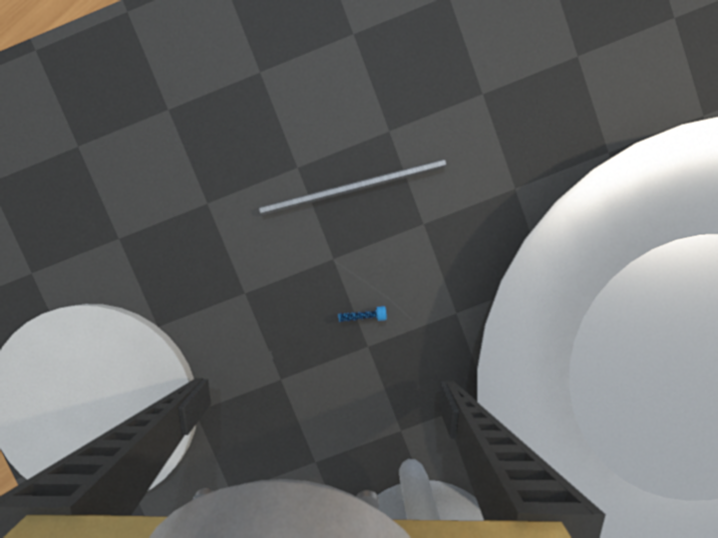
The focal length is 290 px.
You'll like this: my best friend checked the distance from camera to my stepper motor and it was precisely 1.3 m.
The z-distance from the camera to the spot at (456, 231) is 0.13 m.
